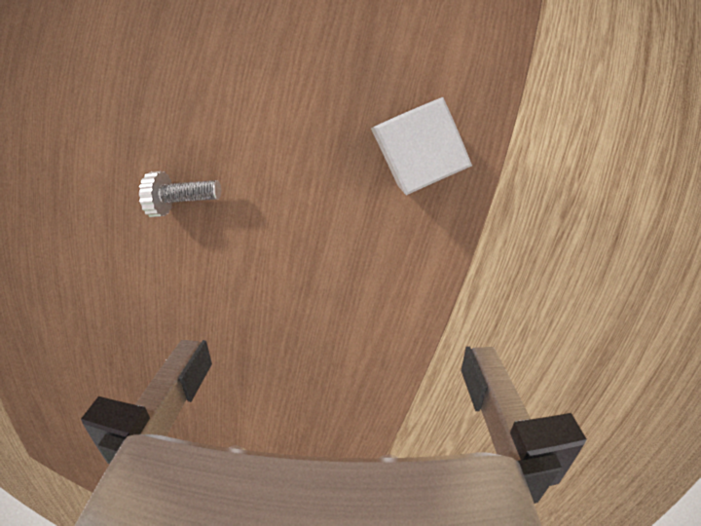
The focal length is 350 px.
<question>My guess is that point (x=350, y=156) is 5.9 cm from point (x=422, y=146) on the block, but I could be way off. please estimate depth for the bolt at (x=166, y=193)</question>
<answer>19 cm</answer>
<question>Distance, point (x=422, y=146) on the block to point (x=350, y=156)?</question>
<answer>5.2 cm</answer>
